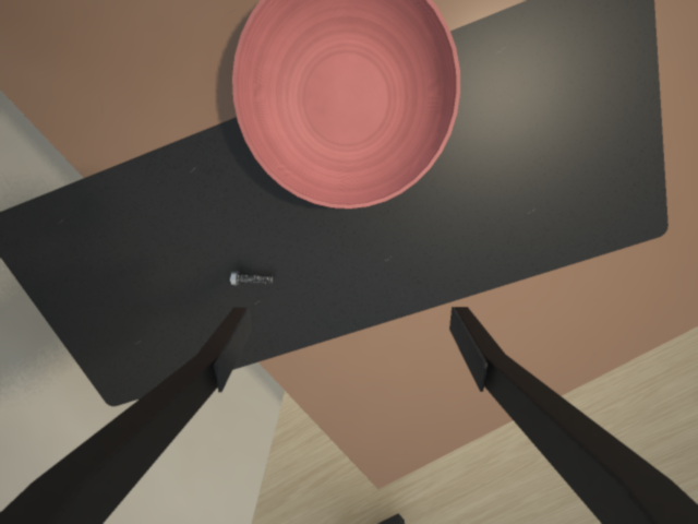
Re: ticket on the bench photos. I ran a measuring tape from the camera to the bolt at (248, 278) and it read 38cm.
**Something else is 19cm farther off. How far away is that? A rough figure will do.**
57cm

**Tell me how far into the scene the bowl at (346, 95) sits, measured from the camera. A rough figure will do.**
33cm

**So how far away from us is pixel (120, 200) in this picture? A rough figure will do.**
36cm

